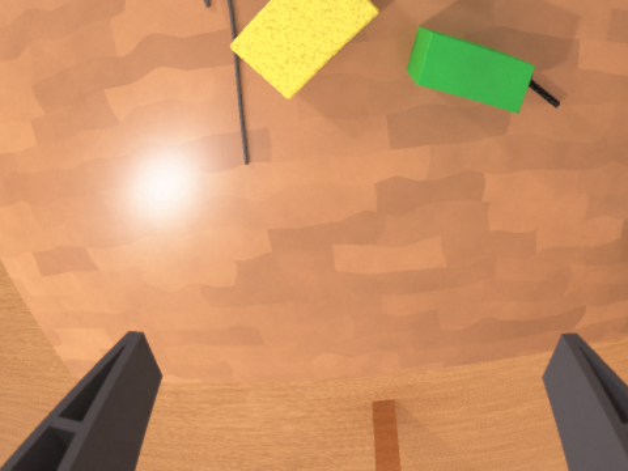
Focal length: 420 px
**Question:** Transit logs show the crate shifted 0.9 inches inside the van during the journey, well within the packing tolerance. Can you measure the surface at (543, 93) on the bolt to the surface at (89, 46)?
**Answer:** 17.4 inches

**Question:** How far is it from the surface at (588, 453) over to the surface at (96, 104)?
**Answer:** 18.3 inches

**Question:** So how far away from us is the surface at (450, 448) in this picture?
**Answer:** 74 inches

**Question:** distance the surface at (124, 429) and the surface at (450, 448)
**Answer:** 86.6 inches

